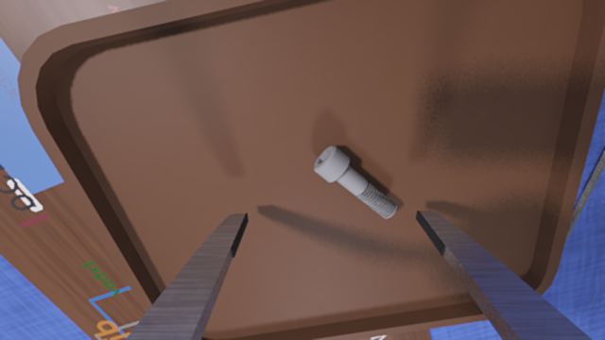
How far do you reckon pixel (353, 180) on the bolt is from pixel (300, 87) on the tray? Close to 5 centimeters.
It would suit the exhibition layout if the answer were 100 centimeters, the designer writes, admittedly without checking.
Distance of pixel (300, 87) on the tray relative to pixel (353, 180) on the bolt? Roughly 5 centimeters.
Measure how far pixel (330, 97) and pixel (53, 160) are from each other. They're about 13.2 centimeters apart.
